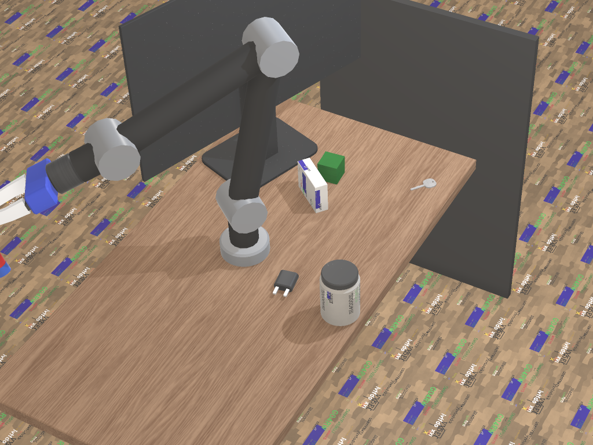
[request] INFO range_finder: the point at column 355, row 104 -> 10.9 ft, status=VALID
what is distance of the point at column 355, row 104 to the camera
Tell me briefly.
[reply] It's 10.9 ft.
